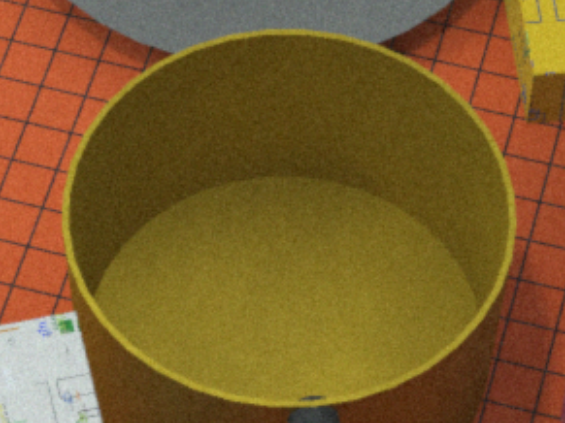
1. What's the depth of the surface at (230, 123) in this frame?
1.37 metres
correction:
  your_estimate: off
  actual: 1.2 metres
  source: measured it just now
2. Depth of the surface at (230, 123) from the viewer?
1.2 metres
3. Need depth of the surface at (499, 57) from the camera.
1.28 metres
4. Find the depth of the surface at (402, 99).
1.17 metres
